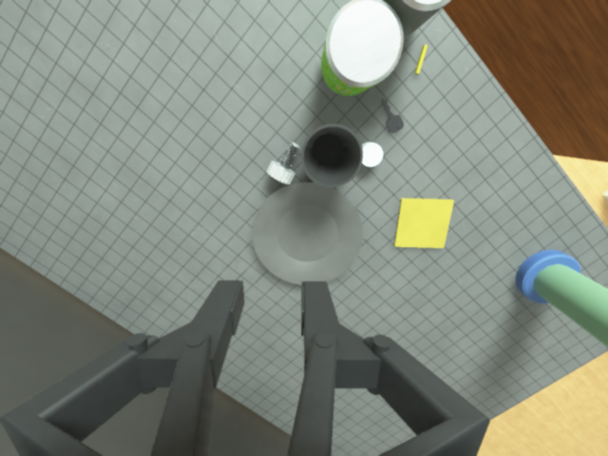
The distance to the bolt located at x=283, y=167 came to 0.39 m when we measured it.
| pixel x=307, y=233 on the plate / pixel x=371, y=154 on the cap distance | 0.151 m. |
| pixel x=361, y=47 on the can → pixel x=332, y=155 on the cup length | 0.153 m. |
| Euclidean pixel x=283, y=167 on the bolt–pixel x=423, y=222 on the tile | 0.228 m. |
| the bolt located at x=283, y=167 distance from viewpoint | 0.39 m. |
